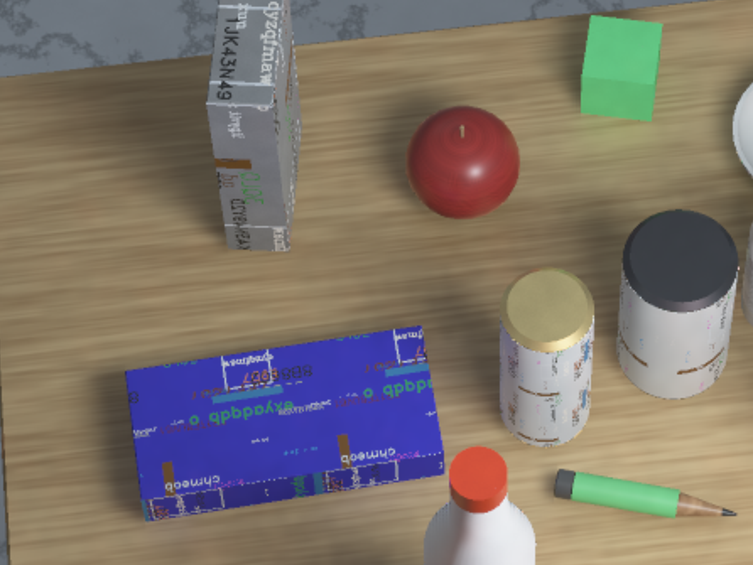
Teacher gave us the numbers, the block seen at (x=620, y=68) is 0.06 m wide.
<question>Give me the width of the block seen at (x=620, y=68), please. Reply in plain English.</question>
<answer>Width-wise, the block seen at (x=620, y=68) comes in at 0.06 m.</answer>
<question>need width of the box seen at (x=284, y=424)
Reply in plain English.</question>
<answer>The box seen at (x=284, y=424) has a width of 0.12 m.</answer>
